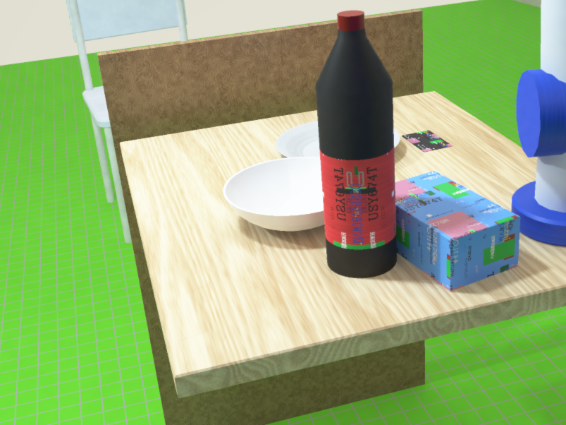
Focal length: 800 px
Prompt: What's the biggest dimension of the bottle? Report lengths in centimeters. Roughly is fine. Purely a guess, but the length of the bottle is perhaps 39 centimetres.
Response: 32 centimetres

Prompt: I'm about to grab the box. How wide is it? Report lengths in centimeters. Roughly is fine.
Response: 16 centimetres

